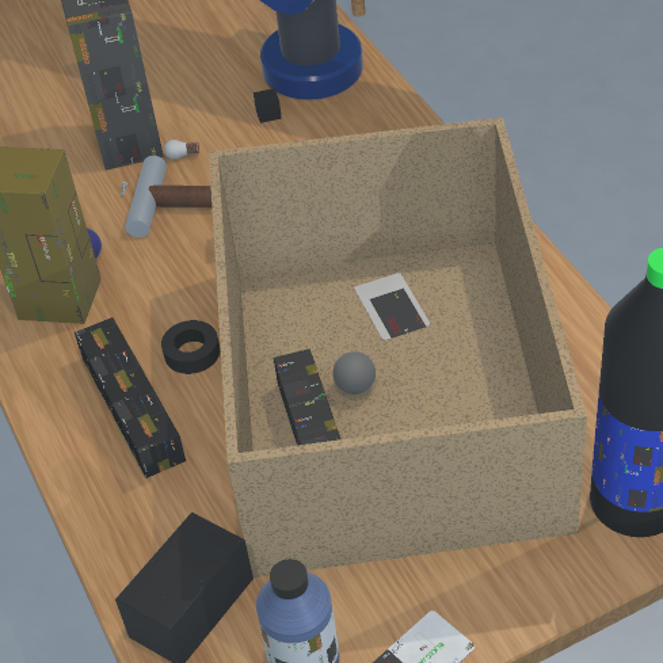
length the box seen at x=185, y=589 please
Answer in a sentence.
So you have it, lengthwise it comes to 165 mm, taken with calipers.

The span of the box seen at x=185, y=589 along its longest direction is 165 mm.

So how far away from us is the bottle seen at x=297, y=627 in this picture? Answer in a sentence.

The bottle seen at x=297, y=627 has a depth from the camera of 1556 mm.

